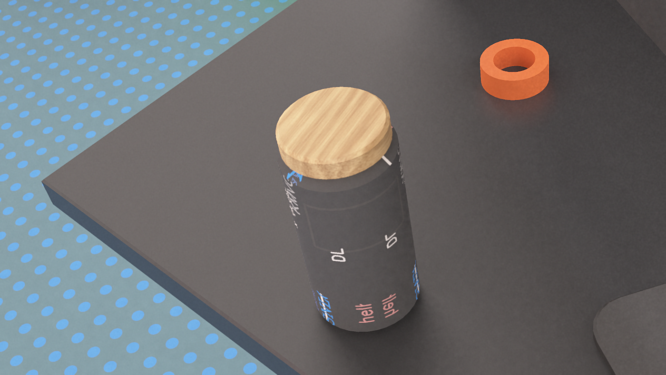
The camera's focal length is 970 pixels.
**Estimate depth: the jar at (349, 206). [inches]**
around 20.7 inches

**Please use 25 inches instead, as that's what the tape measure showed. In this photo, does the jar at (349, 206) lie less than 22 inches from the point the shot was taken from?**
no

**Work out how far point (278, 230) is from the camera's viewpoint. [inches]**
around 32.6 inches

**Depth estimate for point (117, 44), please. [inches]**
around 122.5 inches

